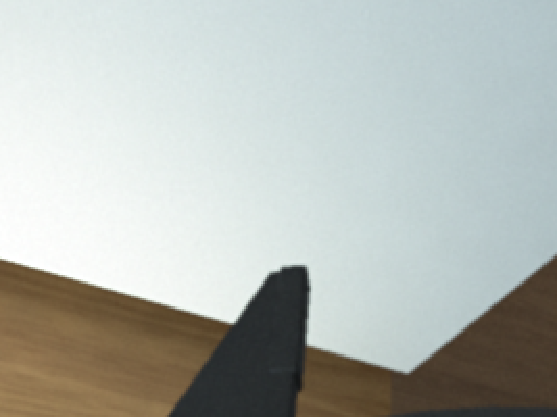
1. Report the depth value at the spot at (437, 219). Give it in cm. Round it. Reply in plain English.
The spot at (437, 219) sits about 52 centimeters away.
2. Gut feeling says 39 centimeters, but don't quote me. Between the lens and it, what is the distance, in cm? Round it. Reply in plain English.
It's roughly 52 centimeters from the lens.
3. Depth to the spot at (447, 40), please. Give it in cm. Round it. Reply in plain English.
The camera is 39 centimeters from the spot at (447, 40).
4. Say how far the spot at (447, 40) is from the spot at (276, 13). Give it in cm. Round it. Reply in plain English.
Roughly 10 centimeters.
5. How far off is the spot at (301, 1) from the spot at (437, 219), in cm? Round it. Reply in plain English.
Somewhere around 22 centimeters.
